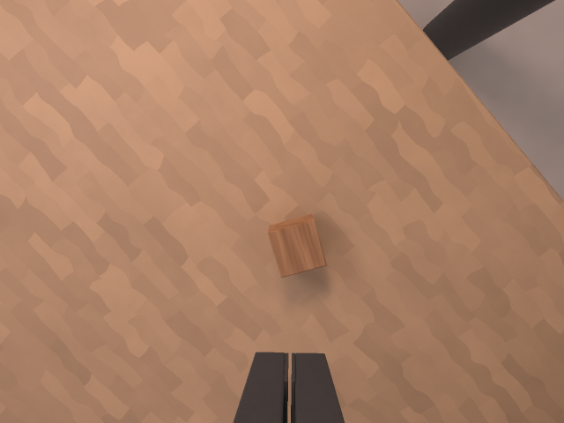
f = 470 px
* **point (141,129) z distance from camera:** 0.442 meters
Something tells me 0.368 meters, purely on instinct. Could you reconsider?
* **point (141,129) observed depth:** 0.442 meters
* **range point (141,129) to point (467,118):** 0.306 meters
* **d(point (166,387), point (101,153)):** 0.241 meters
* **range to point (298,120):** 0.44 meters
